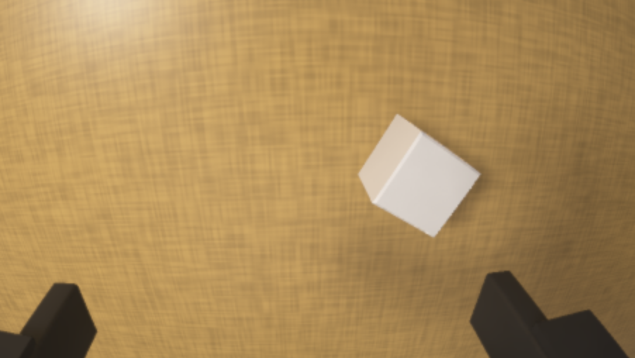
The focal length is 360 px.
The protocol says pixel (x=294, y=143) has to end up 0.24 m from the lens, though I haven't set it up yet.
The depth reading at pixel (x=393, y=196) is 0.17 m.
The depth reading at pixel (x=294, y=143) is 0.2 m.
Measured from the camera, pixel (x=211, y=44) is 0.18 m away.
